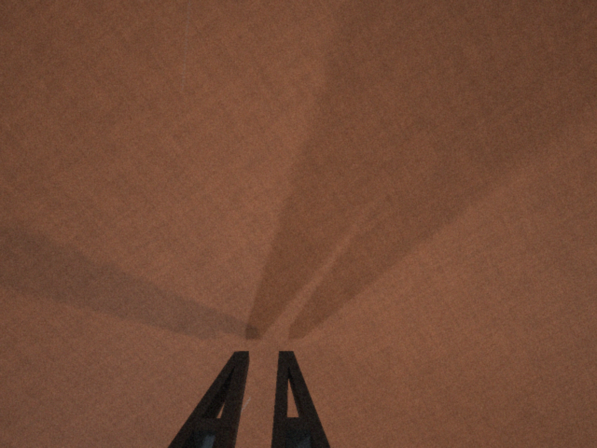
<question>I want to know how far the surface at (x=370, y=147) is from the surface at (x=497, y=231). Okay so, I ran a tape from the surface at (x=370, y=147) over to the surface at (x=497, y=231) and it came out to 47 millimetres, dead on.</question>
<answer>47 millimetres.</answer>
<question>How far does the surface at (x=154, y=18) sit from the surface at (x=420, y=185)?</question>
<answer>80 millimetres.</answer>
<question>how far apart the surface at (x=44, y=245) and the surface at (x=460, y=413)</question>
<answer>151 millimetres.</answer>
